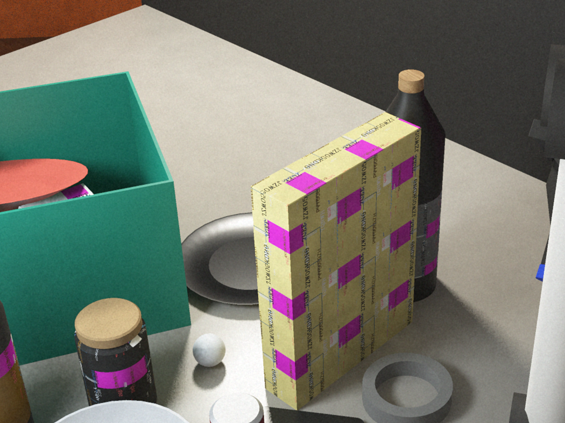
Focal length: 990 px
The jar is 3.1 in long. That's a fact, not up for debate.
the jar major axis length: 3.1 in
